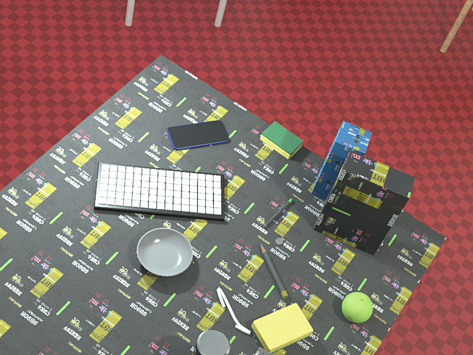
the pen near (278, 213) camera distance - 2 m.
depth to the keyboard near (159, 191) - 1.9 m.
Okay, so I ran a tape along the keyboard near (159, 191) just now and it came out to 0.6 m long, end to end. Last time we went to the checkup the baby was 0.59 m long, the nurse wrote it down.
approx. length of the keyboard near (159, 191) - 0.6 m.
